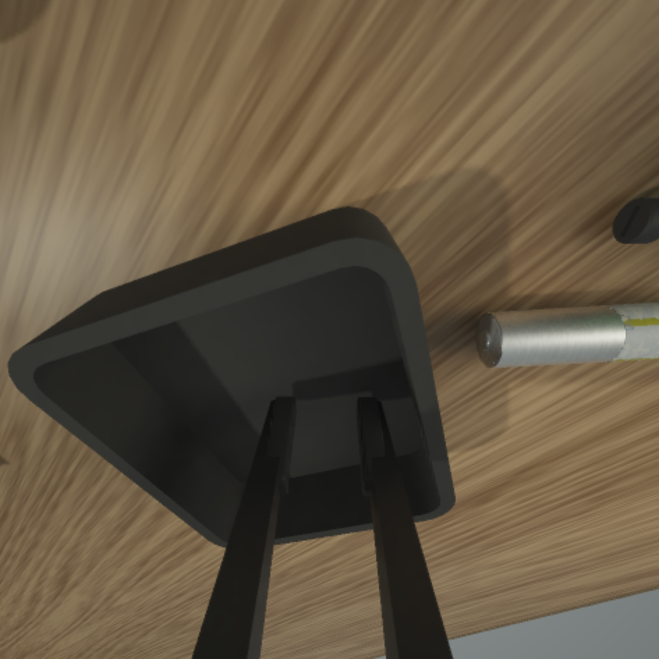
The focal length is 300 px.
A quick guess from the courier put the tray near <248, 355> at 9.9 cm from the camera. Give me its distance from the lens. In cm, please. 11 cm.
